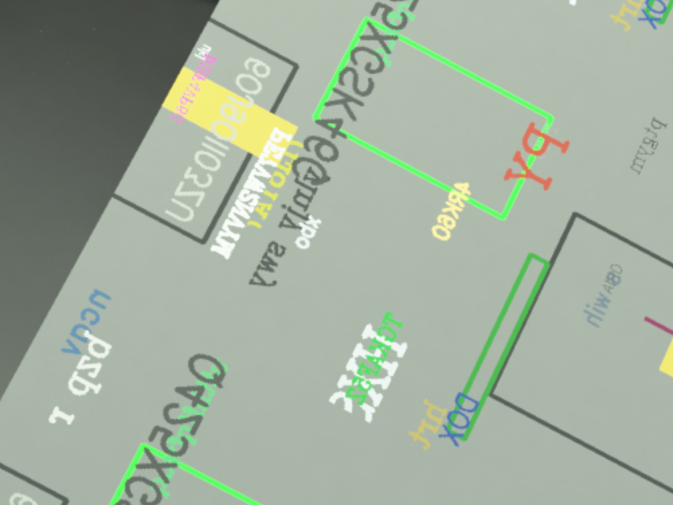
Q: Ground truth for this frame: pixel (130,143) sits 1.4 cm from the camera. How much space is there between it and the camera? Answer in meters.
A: 1.4 cm can't be right. It looks like about 1.427 m.
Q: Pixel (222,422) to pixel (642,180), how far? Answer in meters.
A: About 0.139 m.
